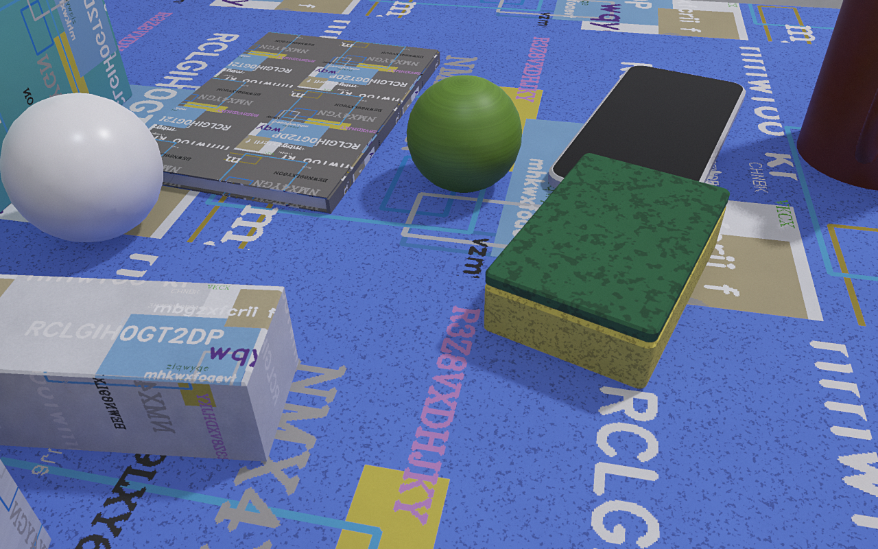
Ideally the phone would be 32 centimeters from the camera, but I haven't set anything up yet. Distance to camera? 41.3 centimeters
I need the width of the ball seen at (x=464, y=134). 5.4 centimeters
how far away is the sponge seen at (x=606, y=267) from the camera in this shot 28.1 centimeters
